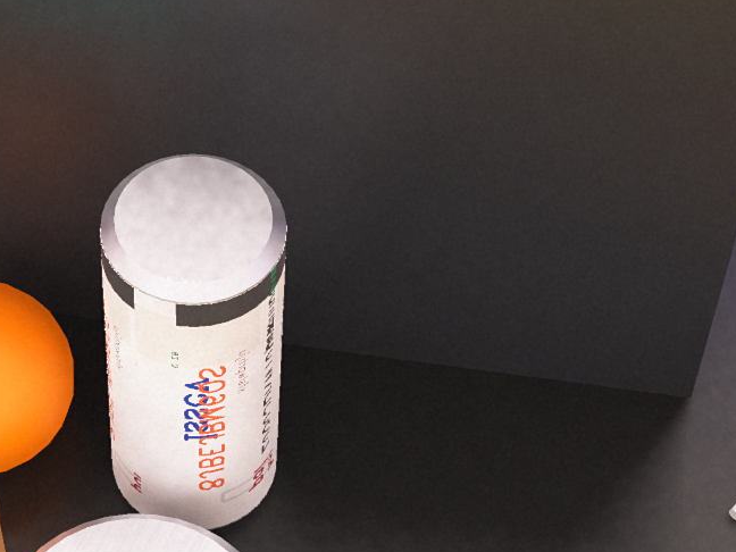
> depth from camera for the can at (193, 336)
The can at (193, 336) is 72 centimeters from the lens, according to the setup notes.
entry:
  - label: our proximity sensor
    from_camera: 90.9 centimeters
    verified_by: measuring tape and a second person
72 centimeters.
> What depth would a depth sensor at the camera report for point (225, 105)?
76 centimeters.
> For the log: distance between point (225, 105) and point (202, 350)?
8 centimeters.
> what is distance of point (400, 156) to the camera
76.9 centimeters.
